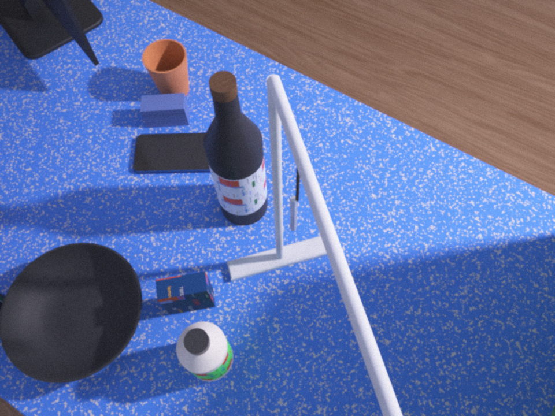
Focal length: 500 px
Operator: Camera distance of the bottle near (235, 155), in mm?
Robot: Around 615 mm.
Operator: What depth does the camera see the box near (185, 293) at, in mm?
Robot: Around 662 mm.
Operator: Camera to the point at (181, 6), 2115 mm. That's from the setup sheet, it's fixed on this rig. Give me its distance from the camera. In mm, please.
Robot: 2115 mm.
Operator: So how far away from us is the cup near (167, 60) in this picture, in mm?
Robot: Around 884 mm.
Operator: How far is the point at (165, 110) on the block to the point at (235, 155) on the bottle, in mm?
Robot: Around 278 mm.
